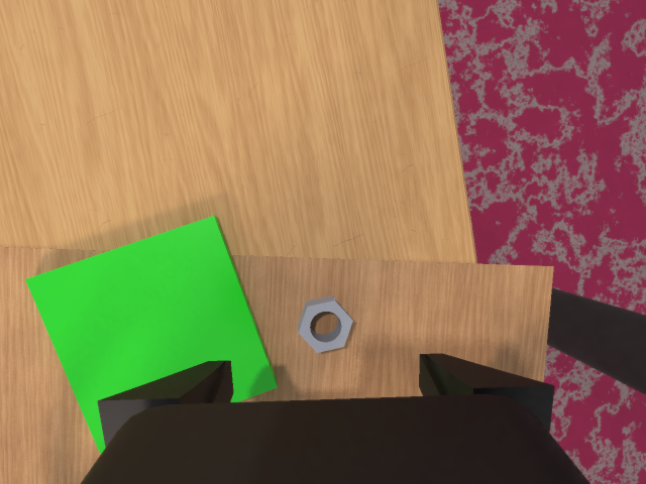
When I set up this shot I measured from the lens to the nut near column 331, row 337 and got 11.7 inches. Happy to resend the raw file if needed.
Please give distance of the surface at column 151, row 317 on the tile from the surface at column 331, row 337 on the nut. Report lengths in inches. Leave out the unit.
5

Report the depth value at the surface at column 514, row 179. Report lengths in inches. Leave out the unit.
58.7

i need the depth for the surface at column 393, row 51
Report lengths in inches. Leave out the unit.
11.7

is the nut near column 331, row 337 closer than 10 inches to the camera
Nope.

